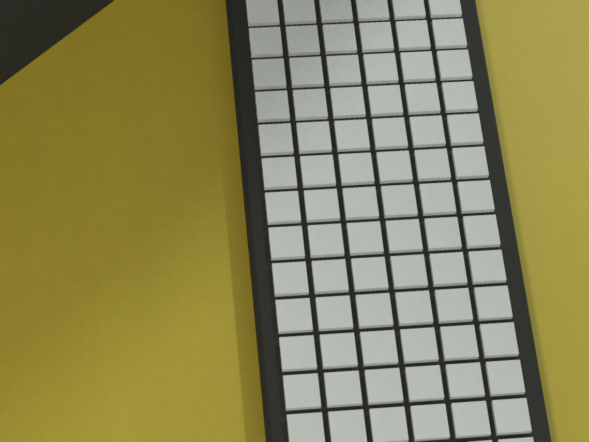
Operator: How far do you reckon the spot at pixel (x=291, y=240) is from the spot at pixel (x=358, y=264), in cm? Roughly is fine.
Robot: Approximately 3 cm.
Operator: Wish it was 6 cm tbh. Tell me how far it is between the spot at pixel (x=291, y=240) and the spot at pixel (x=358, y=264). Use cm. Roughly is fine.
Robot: Approximately 3 cm.
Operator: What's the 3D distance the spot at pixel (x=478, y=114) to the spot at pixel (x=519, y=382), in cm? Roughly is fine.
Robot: Approximately 14 cm.
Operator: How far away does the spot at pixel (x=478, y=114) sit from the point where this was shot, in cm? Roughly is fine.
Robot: Approximately 82 cm.
